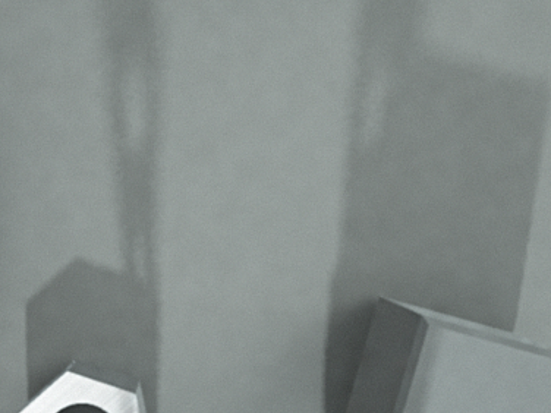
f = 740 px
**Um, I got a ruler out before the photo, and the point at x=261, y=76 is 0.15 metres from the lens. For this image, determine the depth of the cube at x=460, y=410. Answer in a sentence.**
The distance between the lens and the cube at x=460, y=410 is 0.124 metres.

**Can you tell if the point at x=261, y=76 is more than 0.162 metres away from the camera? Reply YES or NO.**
NO.

